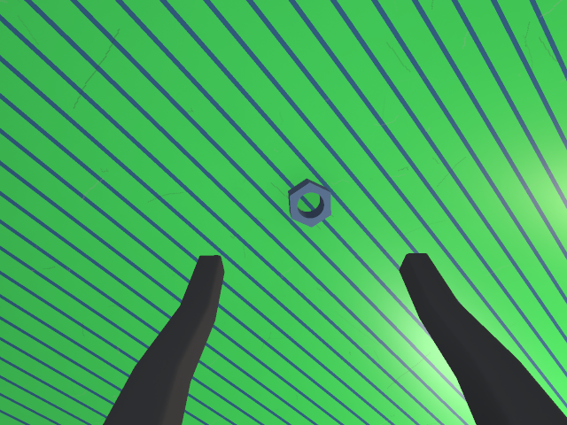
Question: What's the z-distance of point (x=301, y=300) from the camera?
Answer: 20.4 centimetres.

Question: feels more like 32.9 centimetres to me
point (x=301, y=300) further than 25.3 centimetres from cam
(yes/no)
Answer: No.

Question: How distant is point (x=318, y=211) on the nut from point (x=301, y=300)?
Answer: 7.6 centimetres.

